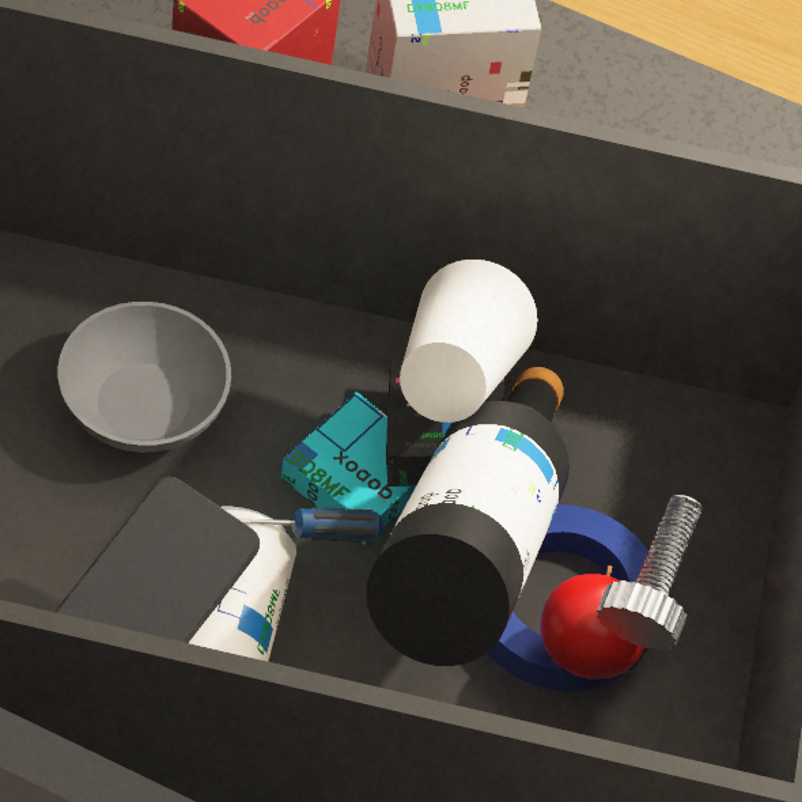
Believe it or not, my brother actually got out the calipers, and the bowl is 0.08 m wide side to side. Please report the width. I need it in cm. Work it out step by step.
Real size = 8.0 cm (your figure)
So the width is 8.0 cm.
